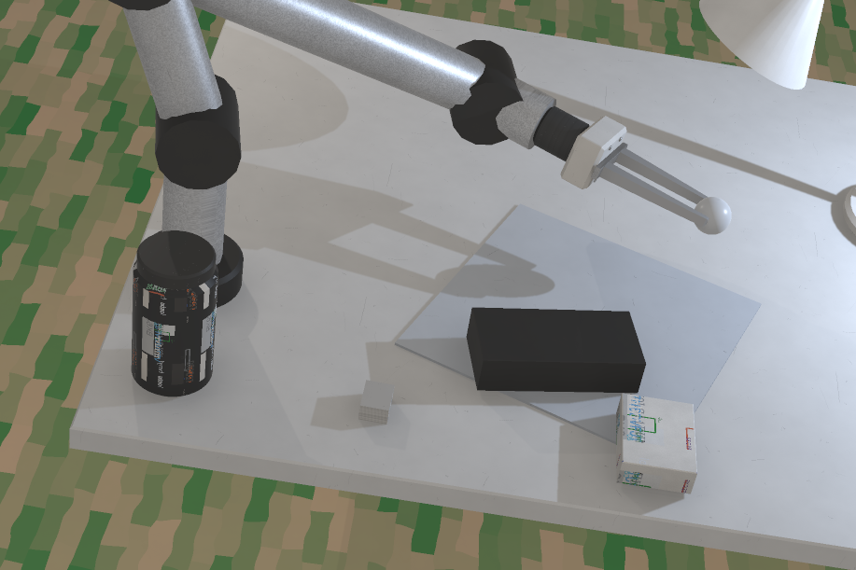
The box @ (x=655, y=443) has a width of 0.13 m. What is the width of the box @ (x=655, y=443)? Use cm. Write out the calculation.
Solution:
Real size = 13.0 cm (your figure)
Answer: 13.0 cm
